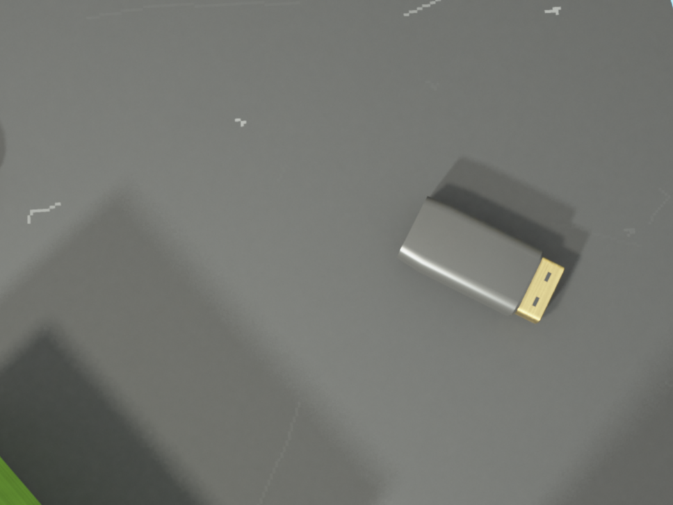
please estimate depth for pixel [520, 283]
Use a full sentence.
Seen from the camera, pixel [520, 283] lies at a depth of 245 millimetres.
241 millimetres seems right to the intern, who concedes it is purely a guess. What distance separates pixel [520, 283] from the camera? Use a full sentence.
The camera sees pixel [520, 283] at a depth of 245 millimetres.
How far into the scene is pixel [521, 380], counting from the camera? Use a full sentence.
Pixel [521, 380] sits 252 millimetres from the camera.
